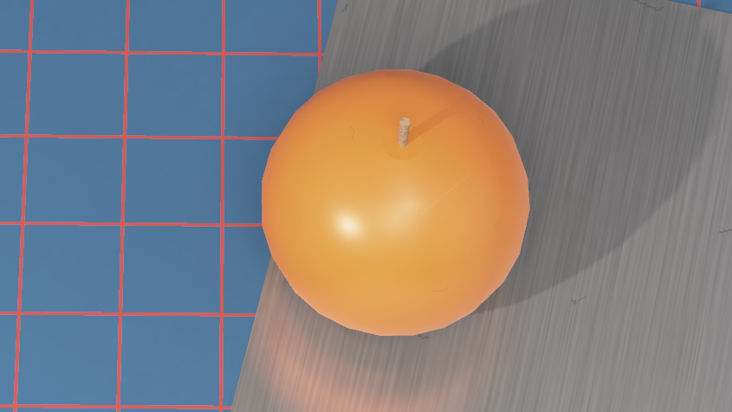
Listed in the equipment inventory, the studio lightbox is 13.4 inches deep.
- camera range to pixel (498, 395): 29.8 inches
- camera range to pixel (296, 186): 28.5 inches
